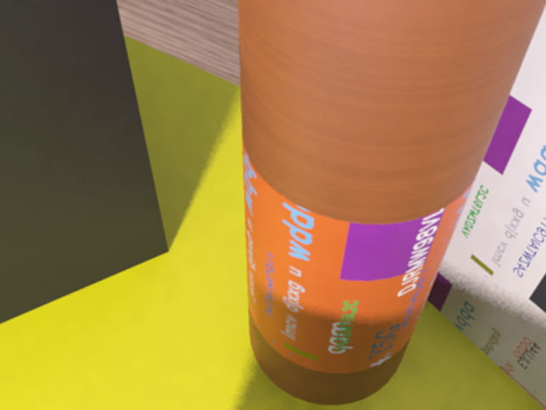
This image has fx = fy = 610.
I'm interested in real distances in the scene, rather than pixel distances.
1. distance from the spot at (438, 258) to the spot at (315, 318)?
5.5 cm.
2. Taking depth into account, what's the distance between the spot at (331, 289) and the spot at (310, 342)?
4.7 cm.
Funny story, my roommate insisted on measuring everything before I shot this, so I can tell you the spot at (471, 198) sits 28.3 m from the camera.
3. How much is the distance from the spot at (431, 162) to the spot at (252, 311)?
14.6 cm.
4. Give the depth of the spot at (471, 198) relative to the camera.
Roughly 28.3 cm. The 28.3 m figure must have the wrong number or unit.
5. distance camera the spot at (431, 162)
17.7 cm.
